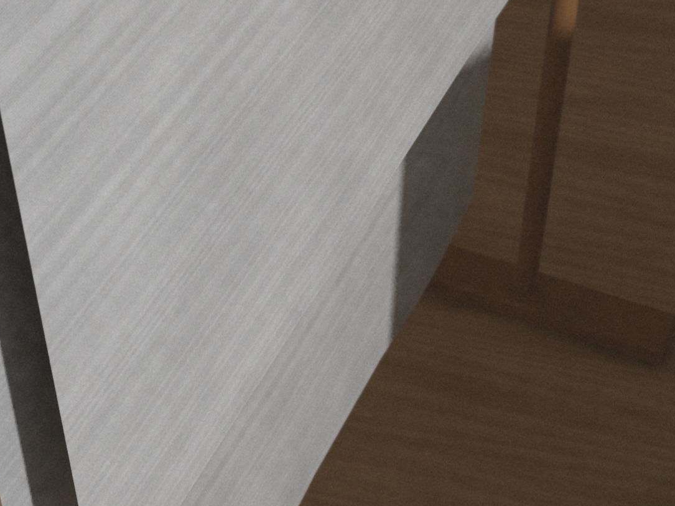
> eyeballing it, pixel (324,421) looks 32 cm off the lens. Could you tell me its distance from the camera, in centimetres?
58.2 cm
